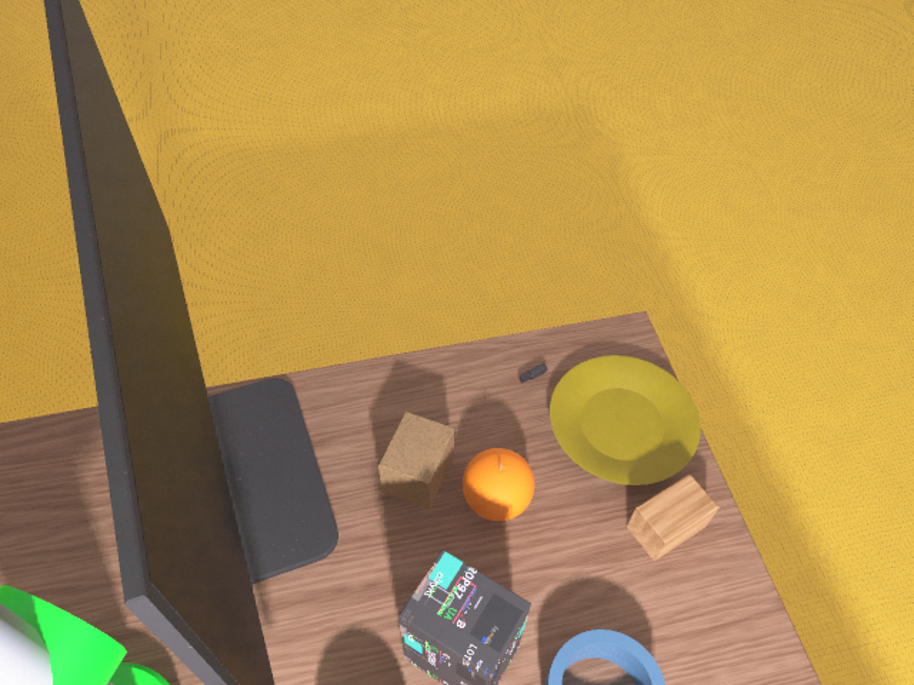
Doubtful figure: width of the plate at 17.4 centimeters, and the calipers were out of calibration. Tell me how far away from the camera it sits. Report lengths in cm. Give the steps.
Actual size ≈ 15.8 cm
Endpoints: (558, 386), (693, 454)
Size in pixels = √((693 − 558)² + (454 − 386)²) = 151 px
Focal length ≈ 780 px
Depth = focal length × actual size ÷ size in pixels = 780 × 15.8 ÷ 151 = 81.6 cm
